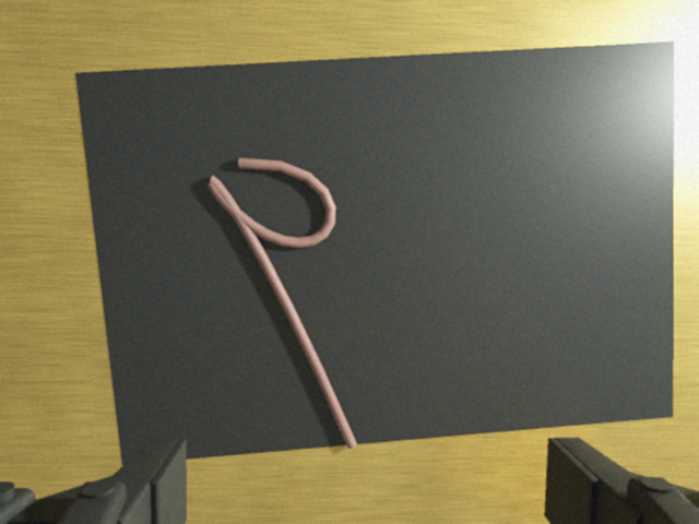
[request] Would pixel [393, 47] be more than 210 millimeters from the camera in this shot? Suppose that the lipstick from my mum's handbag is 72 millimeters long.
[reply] yes
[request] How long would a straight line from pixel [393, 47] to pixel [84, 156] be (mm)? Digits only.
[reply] 207
